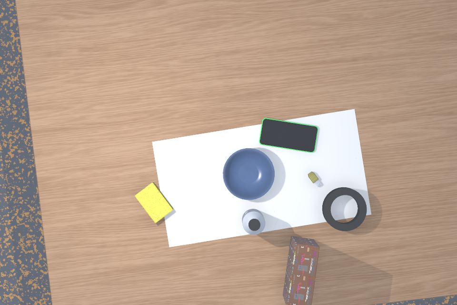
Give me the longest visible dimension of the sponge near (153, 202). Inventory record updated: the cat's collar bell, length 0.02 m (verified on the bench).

0.09 m.

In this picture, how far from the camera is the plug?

3.09 m.

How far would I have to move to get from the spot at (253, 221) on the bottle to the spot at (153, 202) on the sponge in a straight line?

0.3 m.

